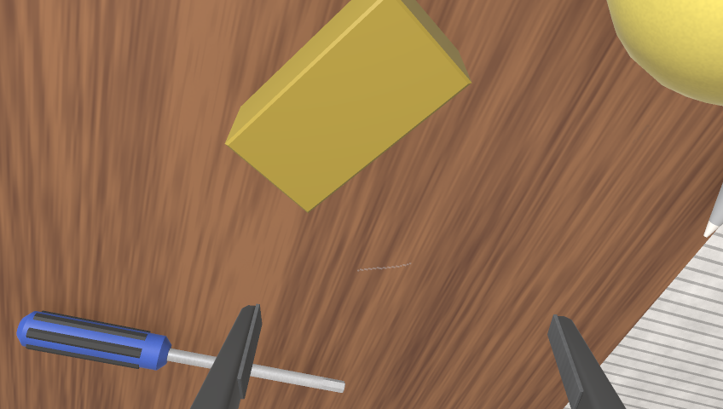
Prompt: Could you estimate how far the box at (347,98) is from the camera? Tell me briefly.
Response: Measured from the camera, the box at (347,98) is 15.1 cm away.

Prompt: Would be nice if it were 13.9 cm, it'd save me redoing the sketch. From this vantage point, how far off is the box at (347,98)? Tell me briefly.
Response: The box at (347,98) has a depth from the camera of 15.1 cm.

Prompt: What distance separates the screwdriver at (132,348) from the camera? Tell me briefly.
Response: Measured from the camera, the screwdriver at (132,348) is 22.8 cm away.

